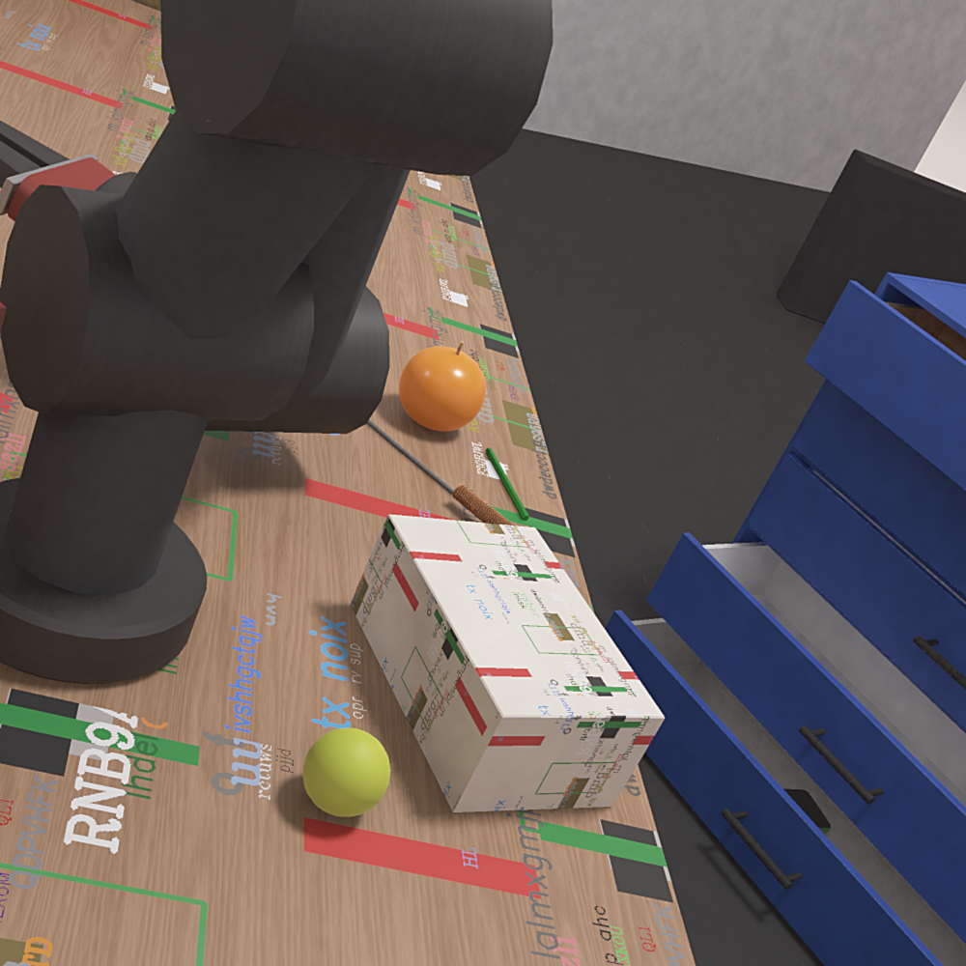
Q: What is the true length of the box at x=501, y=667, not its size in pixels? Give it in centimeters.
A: 17.2
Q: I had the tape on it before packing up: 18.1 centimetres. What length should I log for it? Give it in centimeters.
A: 18.1
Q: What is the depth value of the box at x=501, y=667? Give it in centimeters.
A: 71.3
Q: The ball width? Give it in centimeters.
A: 4.1
